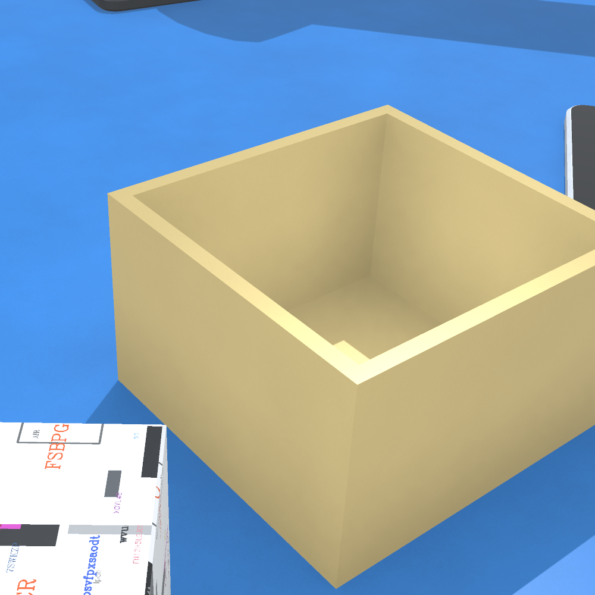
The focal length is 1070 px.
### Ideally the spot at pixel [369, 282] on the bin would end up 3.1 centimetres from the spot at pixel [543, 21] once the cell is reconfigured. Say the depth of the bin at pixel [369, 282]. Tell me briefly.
The bin at pixel [369, 282] sits about 39.5 centimetres away.

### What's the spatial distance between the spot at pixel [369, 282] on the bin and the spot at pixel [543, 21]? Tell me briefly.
About 32.5 centimetres.

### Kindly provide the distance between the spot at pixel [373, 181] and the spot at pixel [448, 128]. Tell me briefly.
It's about 15.4 centimetres.

